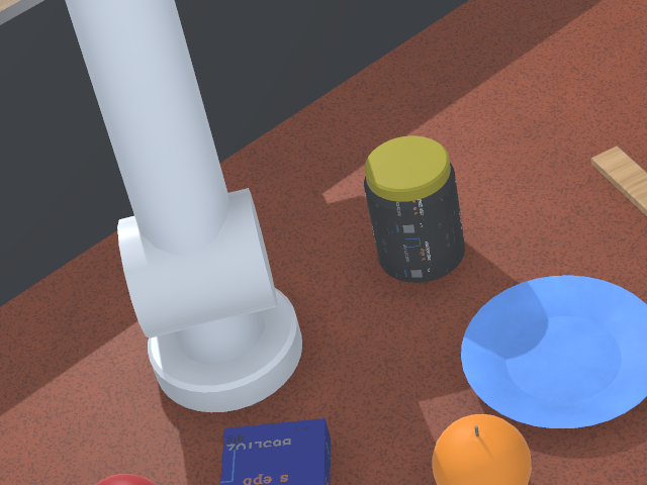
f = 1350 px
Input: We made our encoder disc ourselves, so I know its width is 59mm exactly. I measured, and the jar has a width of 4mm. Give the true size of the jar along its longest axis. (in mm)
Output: 133mm
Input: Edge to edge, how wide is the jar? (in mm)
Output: That 4mm doesn't fit this picture. I'd estimate 79mm.
